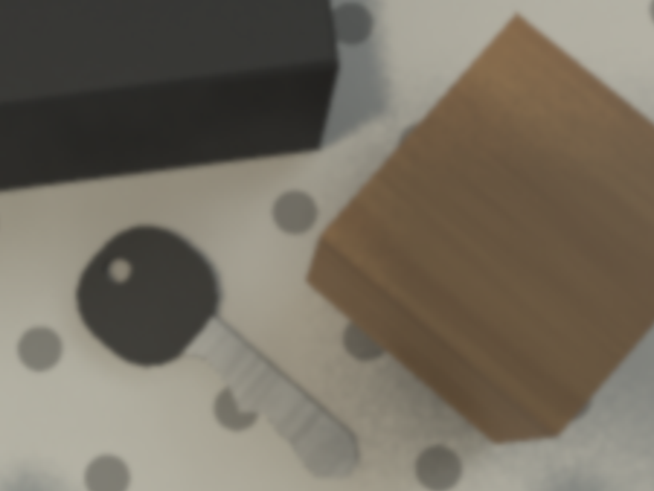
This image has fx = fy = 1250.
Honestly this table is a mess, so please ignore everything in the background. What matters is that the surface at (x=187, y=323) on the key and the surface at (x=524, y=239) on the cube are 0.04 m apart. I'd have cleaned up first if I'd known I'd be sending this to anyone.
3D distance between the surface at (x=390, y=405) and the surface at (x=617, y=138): 0.04 m
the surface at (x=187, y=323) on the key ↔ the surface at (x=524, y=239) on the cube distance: 0.04 m
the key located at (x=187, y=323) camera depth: 0.14 m
